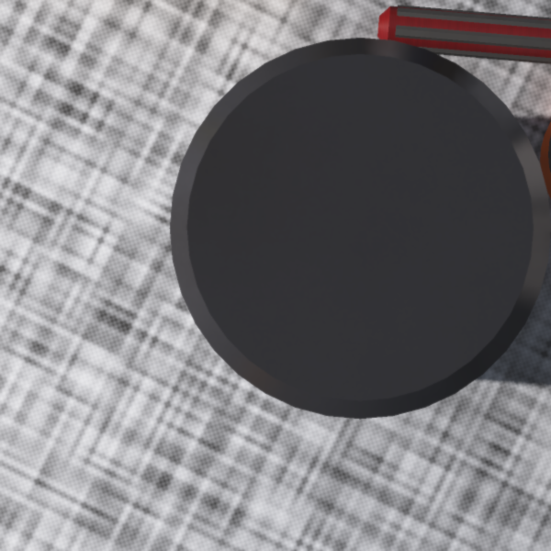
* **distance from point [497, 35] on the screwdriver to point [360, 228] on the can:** 12 cm
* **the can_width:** 7 cm
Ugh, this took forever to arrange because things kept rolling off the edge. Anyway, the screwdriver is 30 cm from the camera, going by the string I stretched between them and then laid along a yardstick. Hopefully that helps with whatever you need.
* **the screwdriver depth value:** 30 cm
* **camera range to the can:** 20 cm
